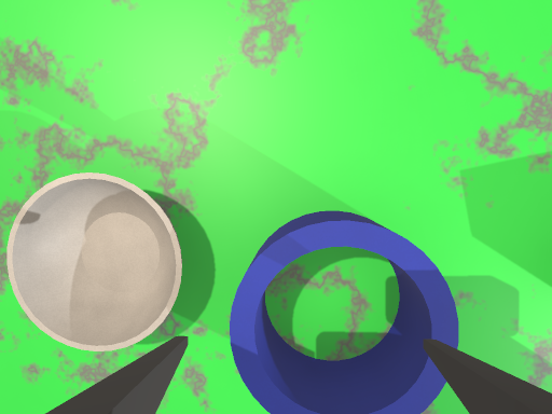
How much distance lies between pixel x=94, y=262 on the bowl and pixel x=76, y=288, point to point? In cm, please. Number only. 1.7
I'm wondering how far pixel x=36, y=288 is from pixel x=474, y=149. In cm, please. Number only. 24.6
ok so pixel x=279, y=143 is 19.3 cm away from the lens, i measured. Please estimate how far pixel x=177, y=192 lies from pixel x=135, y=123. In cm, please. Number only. 4.6
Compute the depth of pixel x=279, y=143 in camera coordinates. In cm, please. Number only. 19.3
